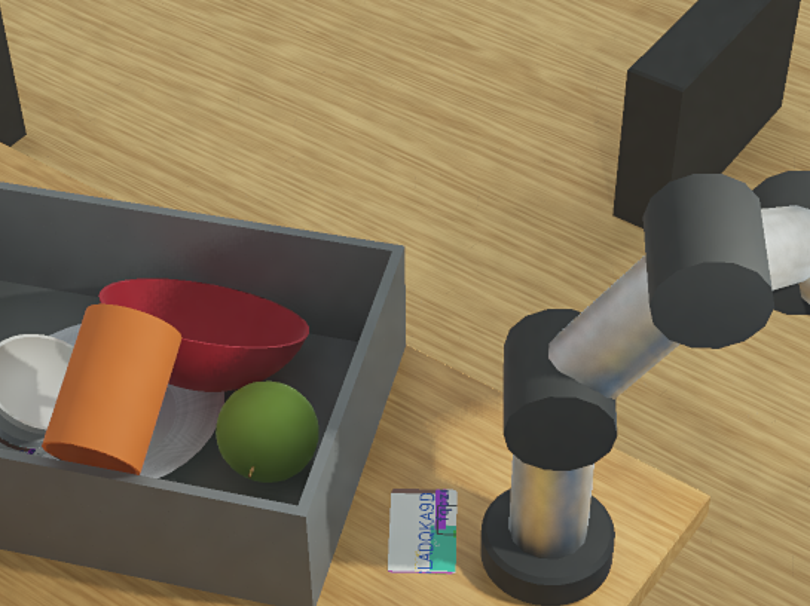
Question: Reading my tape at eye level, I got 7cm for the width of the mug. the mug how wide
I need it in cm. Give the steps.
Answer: Actual span: about 7.0 cm (your figure)
So the width is 7.0 cm.
